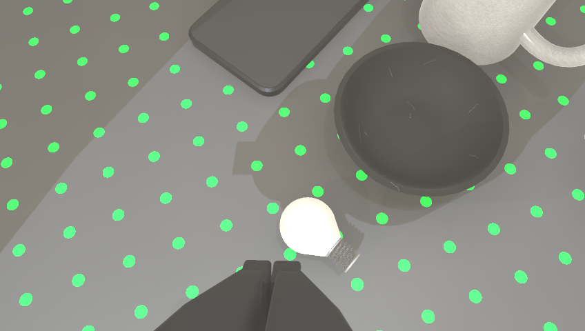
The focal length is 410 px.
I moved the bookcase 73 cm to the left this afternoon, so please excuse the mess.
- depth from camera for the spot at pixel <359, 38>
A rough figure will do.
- 25 cm.
